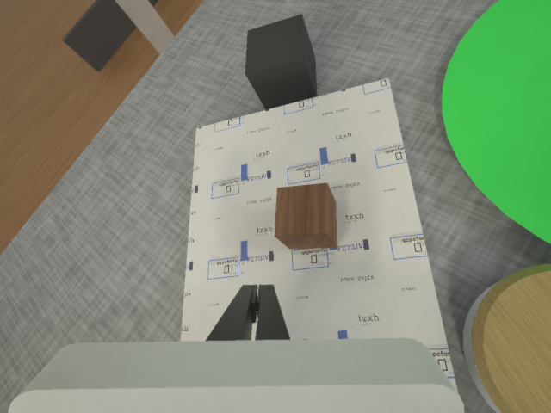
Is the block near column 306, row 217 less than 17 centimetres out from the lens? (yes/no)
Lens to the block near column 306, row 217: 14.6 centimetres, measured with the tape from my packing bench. Yes.
